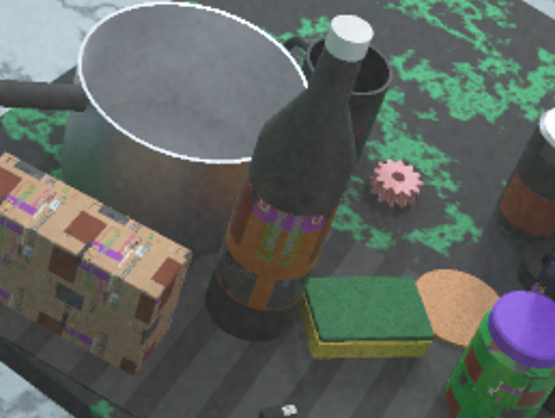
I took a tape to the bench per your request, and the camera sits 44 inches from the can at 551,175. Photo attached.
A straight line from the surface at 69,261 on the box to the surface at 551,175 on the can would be 14.8 inches long.
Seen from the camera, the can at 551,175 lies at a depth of 44 inches.
